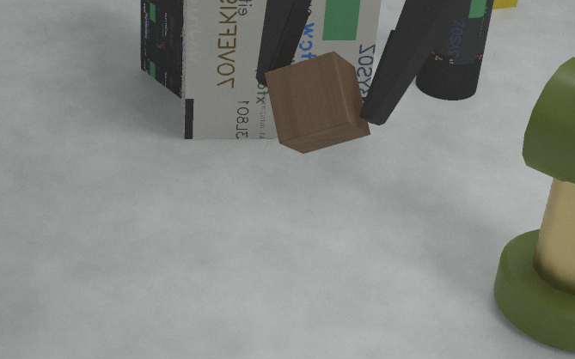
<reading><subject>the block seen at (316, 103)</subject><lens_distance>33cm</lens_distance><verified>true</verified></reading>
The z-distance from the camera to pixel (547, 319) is 64.6cm.
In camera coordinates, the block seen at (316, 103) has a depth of 33cm.
